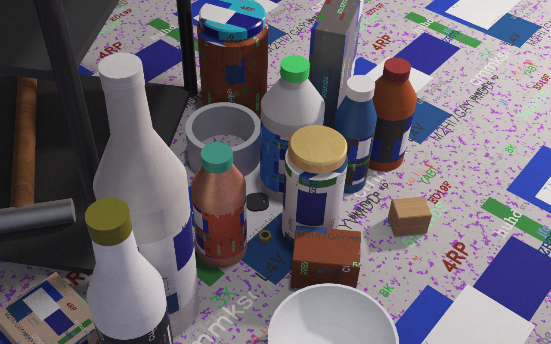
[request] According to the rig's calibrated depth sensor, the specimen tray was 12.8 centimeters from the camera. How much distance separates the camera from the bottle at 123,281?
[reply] 48.3 centimeters
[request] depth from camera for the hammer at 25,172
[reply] 75.1 centimeters
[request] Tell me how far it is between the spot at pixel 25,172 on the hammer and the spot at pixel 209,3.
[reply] 29.6 centimeters
